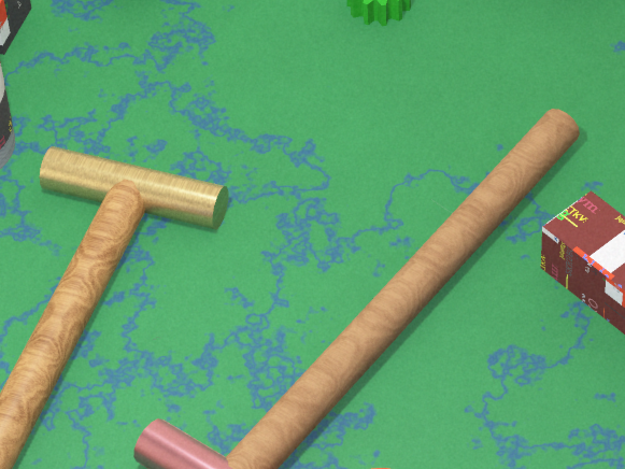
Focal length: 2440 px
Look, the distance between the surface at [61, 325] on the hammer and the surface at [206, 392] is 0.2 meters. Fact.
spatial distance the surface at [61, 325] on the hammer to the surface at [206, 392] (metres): 0.2
